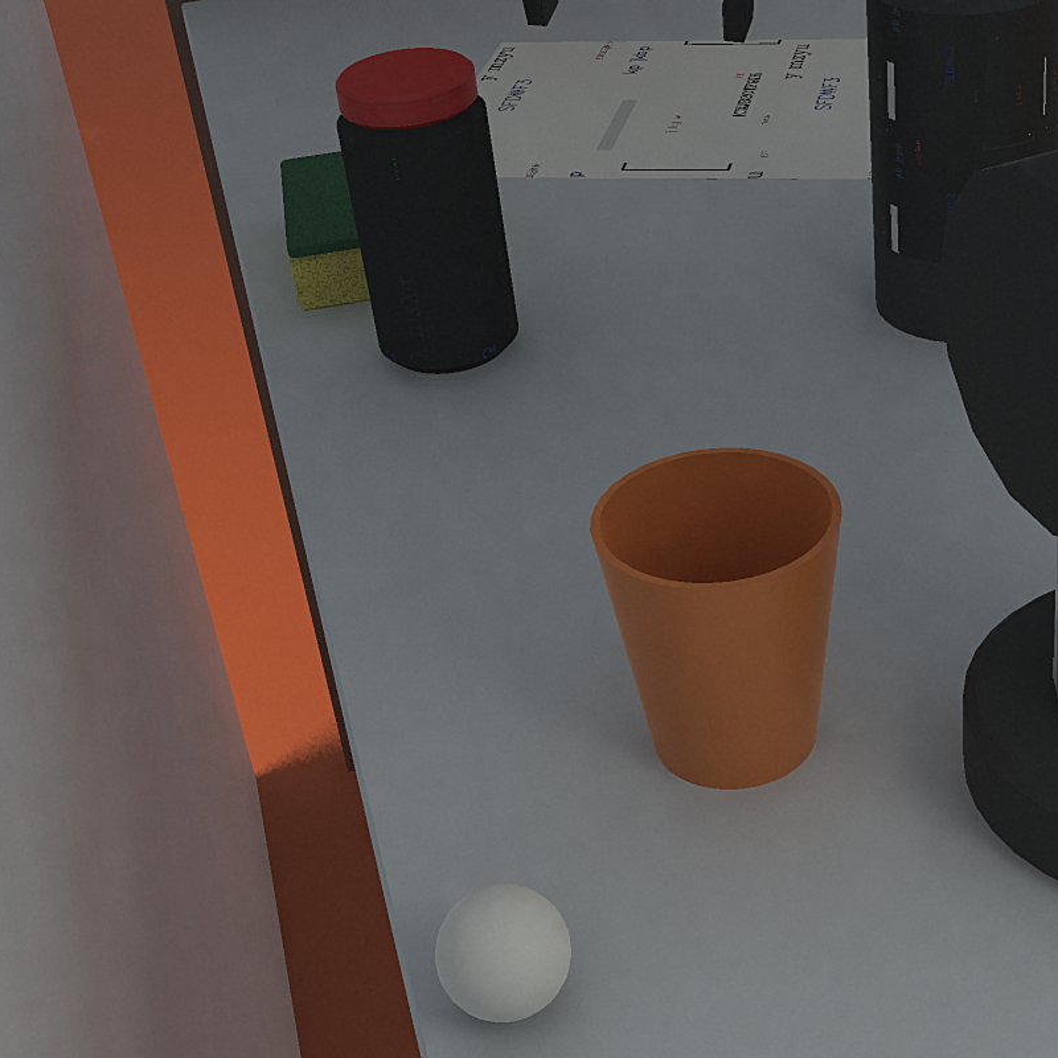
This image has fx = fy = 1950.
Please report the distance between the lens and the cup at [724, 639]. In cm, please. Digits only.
60.9
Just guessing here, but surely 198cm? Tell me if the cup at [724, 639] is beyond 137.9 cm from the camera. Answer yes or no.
no
